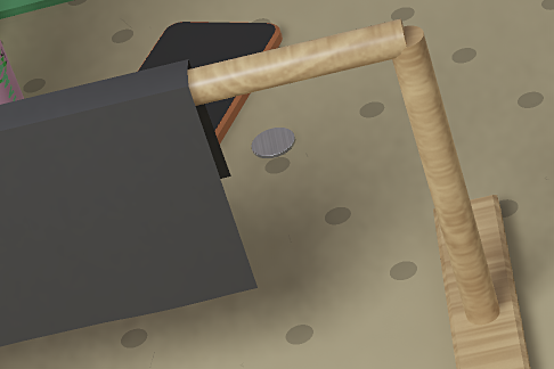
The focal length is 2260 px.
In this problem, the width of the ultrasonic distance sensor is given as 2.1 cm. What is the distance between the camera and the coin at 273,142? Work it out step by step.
Real size ≈ 2.2 cm
Edges: (252, 150), (294, 136)
Size in the image = √((294 - 252)² + (150 - 136)²) = 44 px
Depth = focal length × real size / size in the image = 2260 × 2.2 / 44 = 113.0 cm
